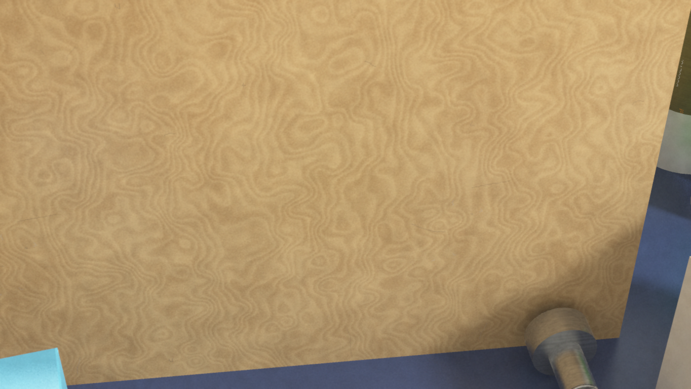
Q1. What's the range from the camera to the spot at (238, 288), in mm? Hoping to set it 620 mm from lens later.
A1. around 504 mm

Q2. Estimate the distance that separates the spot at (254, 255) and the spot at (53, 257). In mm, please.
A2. around 84 mm

